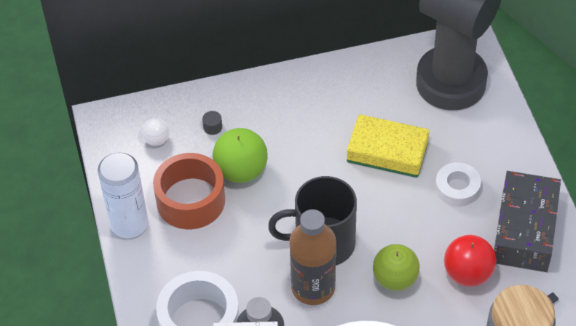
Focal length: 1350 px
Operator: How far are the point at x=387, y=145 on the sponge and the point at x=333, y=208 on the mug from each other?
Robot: 0.13 m
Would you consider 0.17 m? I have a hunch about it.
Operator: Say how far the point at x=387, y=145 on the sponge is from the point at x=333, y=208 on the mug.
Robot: 0.13 m
